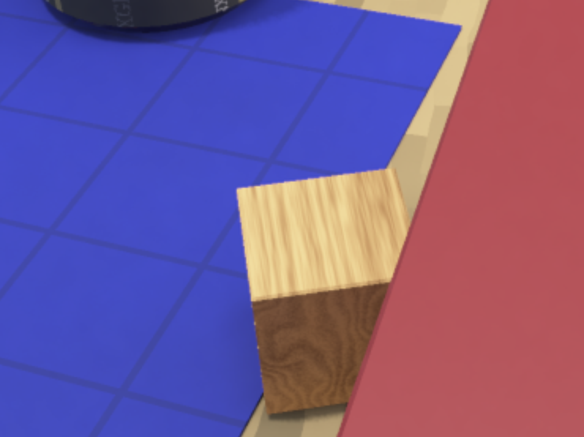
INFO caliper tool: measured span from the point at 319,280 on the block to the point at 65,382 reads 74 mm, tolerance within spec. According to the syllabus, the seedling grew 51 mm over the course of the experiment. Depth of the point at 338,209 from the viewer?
About 313 mm
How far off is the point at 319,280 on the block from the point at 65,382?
74 mm
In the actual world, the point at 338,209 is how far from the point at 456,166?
About 101 mm
